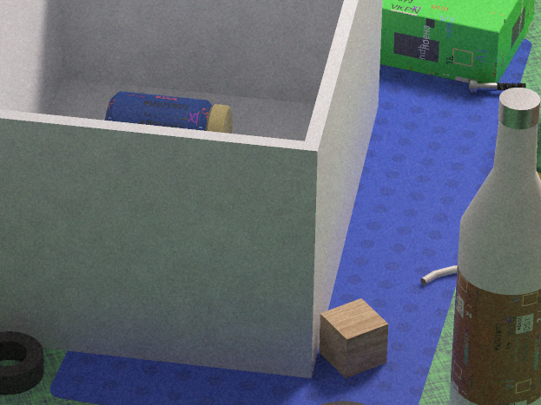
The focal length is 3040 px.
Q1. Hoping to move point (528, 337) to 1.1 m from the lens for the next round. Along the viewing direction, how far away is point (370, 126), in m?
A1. 2.7 m

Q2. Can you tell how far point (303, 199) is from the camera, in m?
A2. 2.33 m

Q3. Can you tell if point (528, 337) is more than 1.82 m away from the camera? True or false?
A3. true

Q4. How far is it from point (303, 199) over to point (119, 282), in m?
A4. 0.18 m

